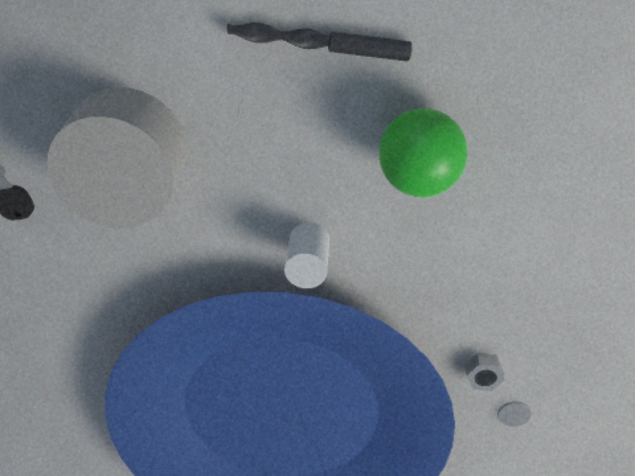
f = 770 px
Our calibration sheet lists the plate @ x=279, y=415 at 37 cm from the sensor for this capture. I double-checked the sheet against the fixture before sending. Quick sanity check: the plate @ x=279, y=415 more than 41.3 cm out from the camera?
no
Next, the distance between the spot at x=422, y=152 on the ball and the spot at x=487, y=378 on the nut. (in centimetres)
approx. 13.5 cm
